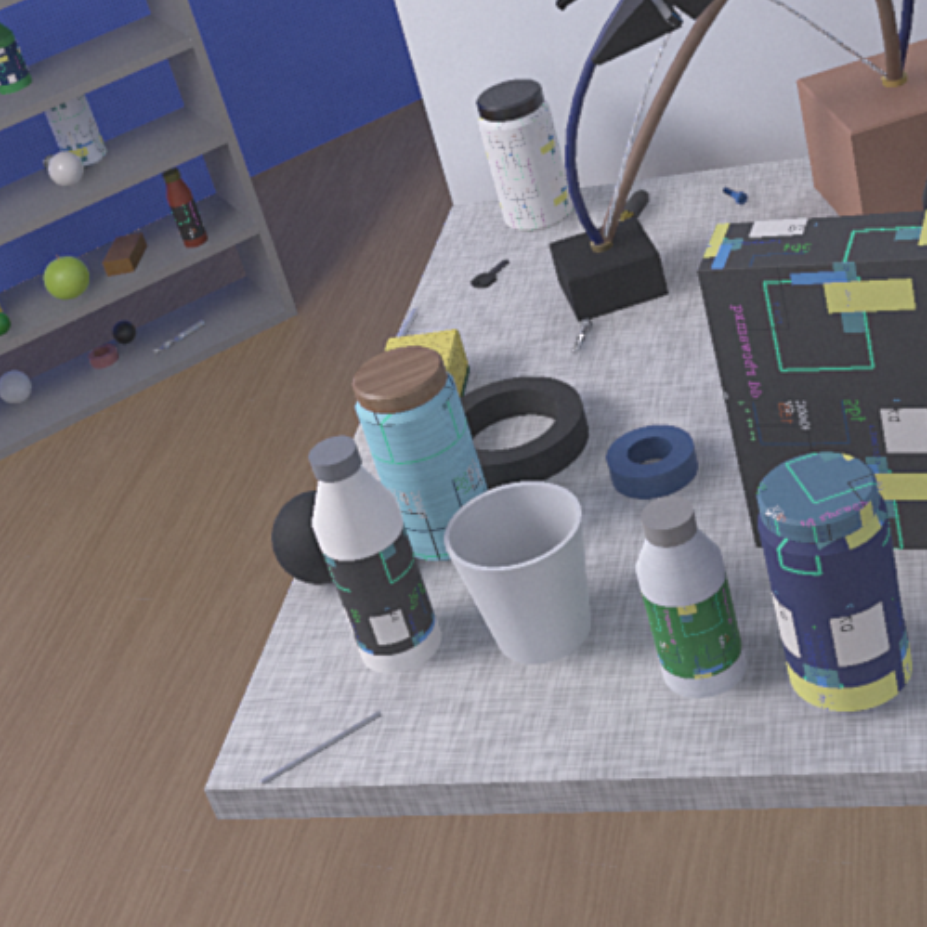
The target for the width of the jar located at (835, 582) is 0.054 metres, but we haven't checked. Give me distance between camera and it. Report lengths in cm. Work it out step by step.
True size ≈ 6.6 cm
Opposite edges: (773, 594), (895, 570)
Size in the image = √((895 − 773)² + (594 − 570)²) = 124 px
Focal length ≈ 1770 px
Depth = focal length × true size / size in the image = 1770 × 6.6 / 124 = 94.2 cm
